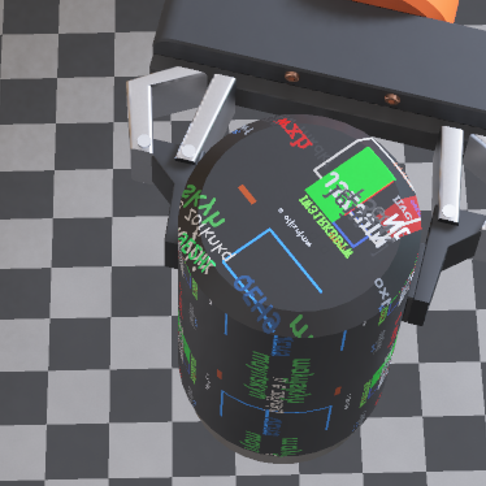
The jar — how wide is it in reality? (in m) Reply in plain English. I'd put it at 0.072 m.
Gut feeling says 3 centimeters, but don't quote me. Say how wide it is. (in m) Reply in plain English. Looks like 0.072 m.
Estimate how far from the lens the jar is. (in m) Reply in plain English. 0.682 m, roughly.
